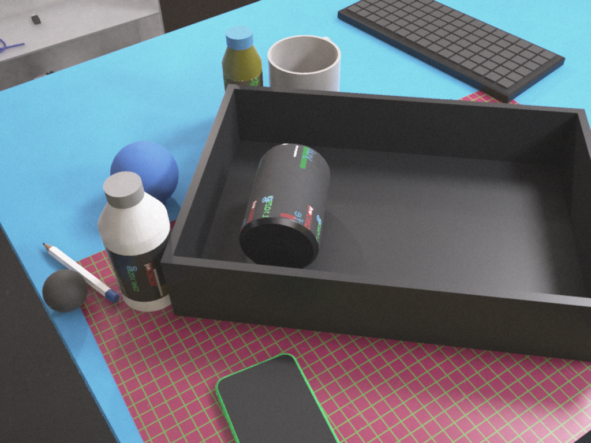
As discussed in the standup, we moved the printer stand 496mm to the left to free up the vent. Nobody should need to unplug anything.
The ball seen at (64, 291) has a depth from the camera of 544mm.
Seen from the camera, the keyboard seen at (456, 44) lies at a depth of 852mm.
